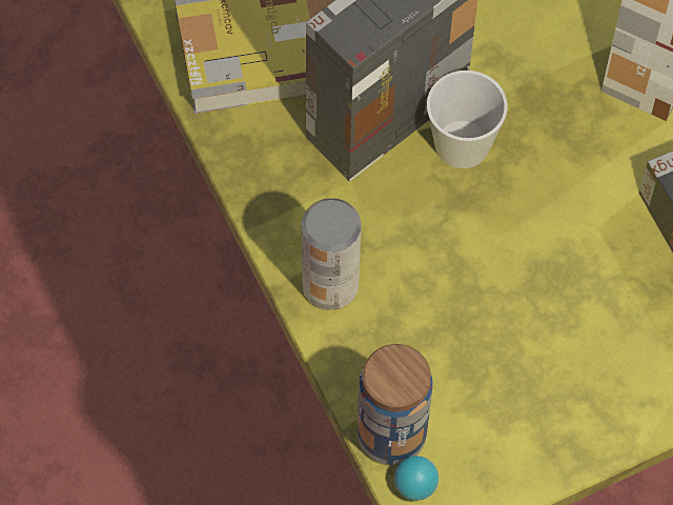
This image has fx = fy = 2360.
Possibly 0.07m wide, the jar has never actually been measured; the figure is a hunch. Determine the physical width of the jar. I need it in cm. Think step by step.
Distance ≈ 203.2 cm
Opposite edges: (358, 401), (429, 407)
Size in the image = √((429 - 358)² + (407 - 401)²) = 71 px
Physical size = distance · size in the image / focal length = 203.2 · 71 / 2360 = 6.1 cm
